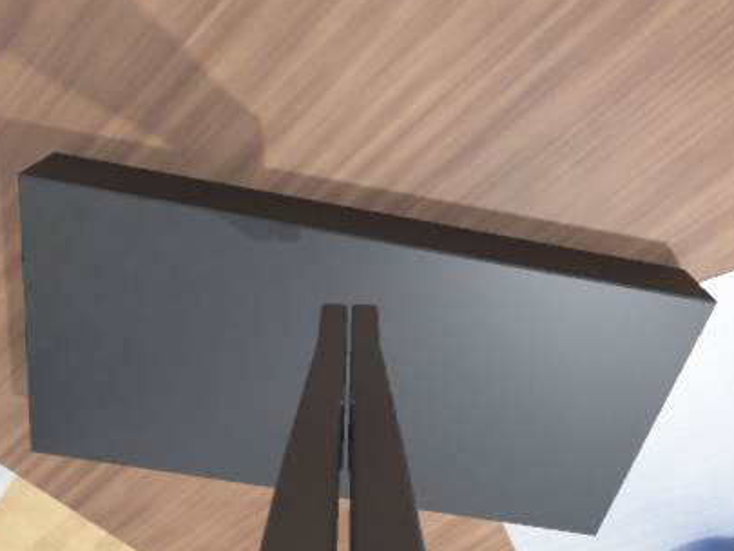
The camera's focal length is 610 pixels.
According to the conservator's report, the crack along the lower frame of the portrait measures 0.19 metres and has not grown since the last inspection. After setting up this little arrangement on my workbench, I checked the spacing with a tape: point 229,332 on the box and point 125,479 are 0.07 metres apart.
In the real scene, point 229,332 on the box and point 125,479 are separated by 0.07 metres, point to point.
